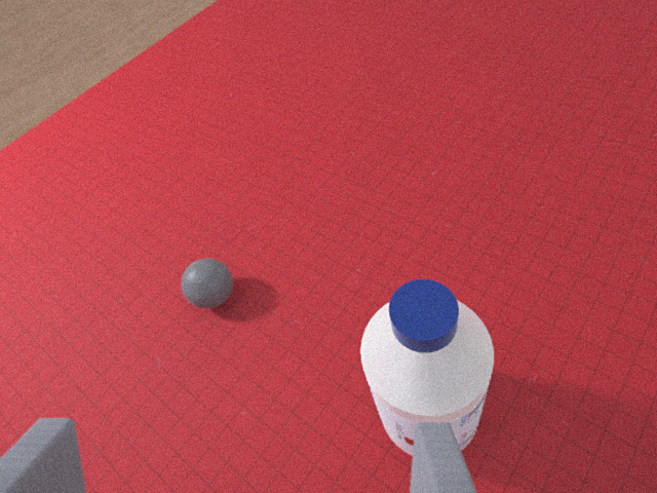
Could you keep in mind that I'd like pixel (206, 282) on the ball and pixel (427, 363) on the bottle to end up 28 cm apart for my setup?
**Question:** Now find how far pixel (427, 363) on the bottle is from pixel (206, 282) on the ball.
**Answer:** ~21.6 cm

